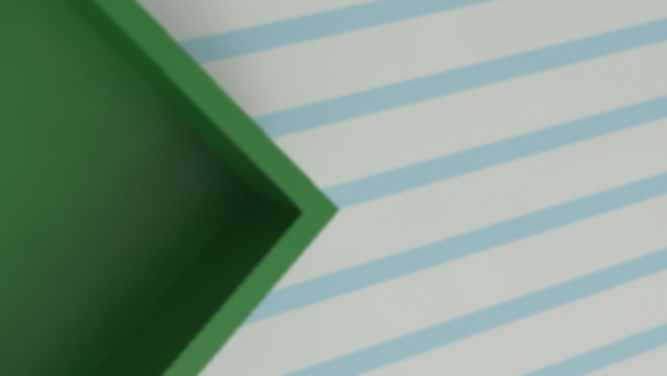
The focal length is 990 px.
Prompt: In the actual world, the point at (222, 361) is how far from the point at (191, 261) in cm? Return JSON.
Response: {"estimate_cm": 2.8}

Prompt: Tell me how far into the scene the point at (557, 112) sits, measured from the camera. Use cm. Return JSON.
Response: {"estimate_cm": 27.7}

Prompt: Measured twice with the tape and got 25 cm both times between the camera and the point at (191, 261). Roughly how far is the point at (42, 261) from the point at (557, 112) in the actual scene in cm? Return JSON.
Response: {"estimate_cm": 15.4}

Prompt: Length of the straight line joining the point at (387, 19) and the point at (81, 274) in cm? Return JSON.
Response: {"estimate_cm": 10.6}

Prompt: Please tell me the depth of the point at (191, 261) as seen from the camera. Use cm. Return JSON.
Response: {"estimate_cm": 25}

